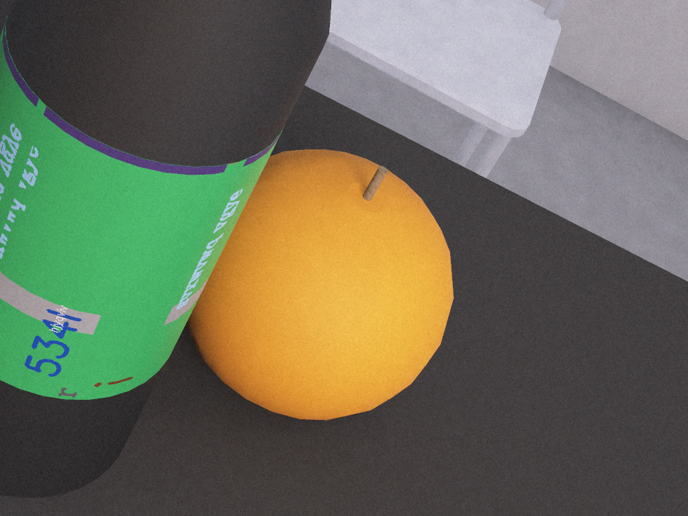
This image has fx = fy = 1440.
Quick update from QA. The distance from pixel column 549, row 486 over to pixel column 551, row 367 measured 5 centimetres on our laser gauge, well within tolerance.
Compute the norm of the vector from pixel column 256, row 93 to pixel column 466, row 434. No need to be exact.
19 centimetres

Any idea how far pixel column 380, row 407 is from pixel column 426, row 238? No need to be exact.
7 centimetres

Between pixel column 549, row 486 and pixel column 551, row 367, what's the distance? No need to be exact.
5 centimetres

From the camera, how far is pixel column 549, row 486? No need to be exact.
43 centimetres

